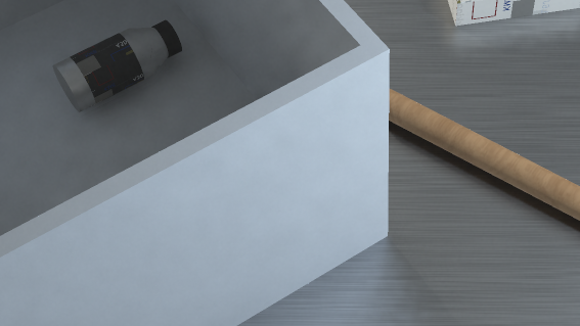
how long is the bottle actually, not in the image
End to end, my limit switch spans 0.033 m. Approximately 0.108 m.
